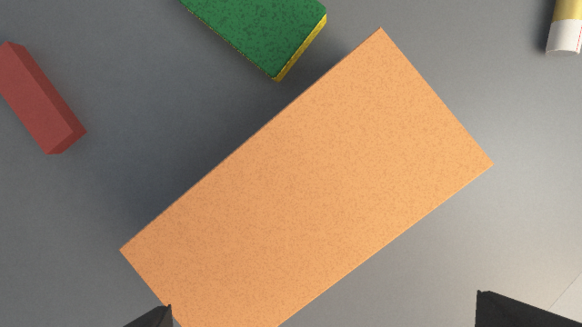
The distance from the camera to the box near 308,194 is 0.184 m.
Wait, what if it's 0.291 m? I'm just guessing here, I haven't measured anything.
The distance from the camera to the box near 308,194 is 0.184 m.
